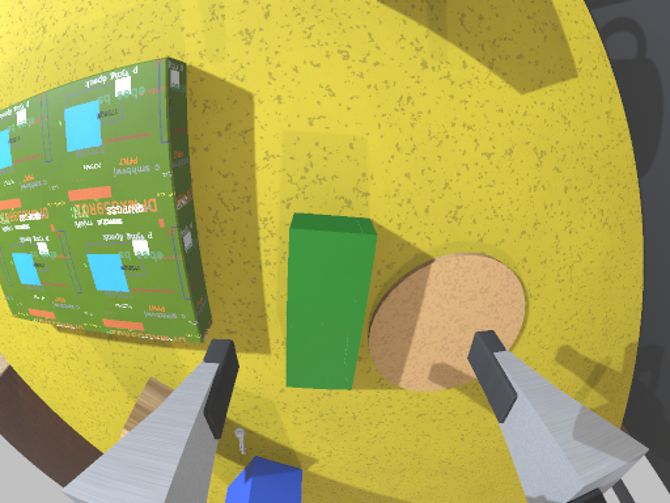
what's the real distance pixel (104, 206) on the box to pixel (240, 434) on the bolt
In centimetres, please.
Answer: 17.6
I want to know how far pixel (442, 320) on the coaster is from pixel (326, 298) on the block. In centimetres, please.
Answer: 7.2
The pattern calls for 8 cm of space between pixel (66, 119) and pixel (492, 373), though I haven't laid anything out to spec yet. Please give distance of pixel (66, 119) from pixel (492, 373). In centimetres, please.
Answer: 19.5
